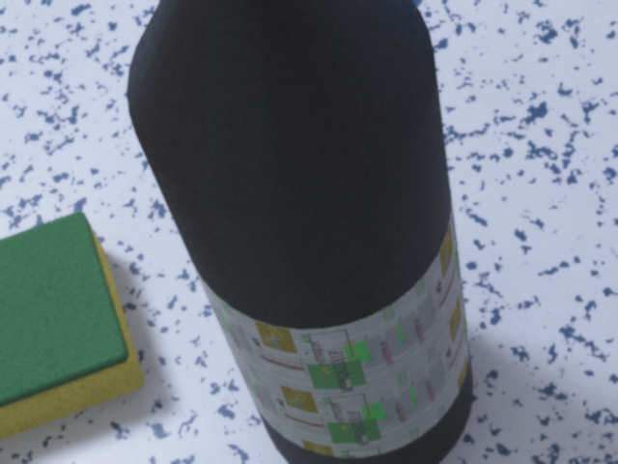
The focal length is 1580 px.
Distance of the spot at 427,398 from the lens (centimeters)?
57.1 cm
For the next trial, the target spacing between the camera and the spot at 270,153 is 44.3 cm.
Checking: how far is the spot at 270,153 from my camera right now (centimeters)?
41.7 cm
